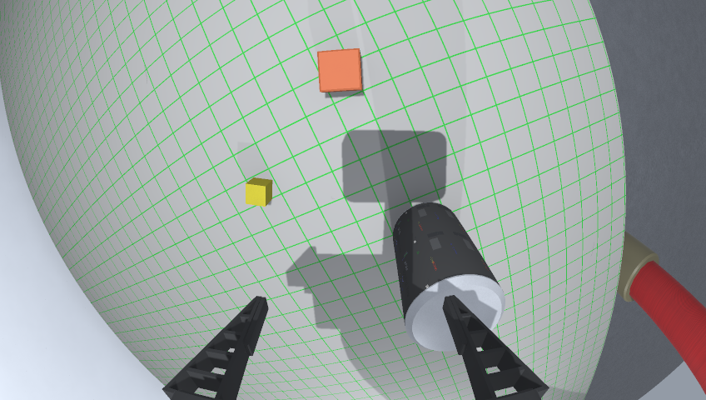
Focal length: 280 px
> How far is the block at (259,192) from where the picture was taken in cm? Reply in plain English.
Maybe 24.2 centimeters.
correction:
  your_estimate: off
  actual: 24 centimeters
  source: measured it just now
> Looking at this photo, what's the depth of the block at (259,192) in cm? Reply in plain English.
The stated value is 24 centimeters.
